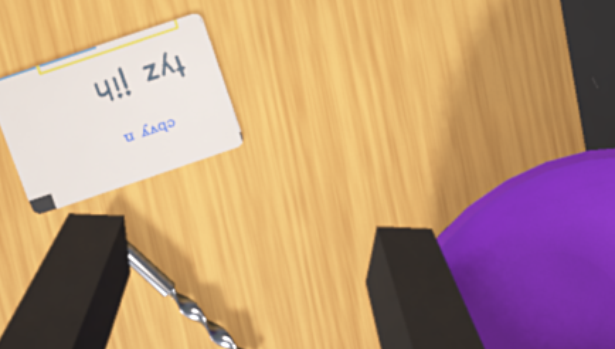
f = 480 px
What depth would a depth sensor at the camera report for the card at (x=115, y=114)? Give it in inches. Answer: 7 inches.
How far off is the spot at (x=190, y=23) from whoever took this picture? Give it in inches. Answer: 6.9 inches.
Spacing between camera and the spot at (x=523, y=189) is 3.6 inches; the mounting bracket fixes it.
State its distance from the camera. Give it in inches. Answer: 3.6 inches.
